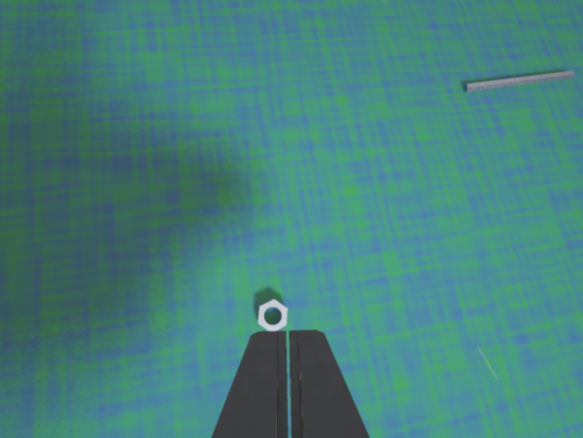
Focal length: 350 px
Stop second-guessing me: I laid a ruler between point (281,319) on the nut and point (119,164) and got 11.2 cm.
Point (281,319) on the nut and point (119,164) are 11.2 cm apart.
